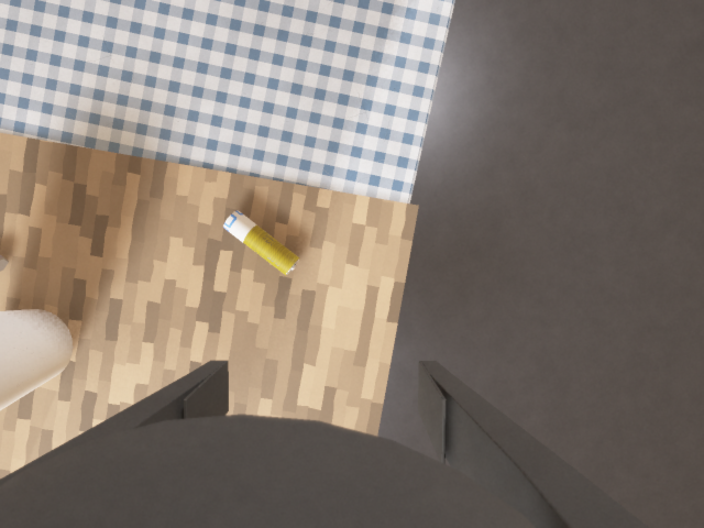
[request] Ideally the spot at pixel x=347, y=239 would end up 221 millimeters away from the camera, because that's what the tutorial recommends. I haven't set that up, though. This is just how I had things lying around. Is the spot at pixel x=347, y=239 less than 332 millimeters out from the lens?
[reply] Yes
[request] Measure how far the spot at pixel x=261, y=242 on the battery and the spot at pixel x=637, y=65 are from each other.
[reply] As the crow flies, the spot at pixel x=261, y=242 on the battery to the spot at pixel x=637, y=65 is 1329 millimeters.
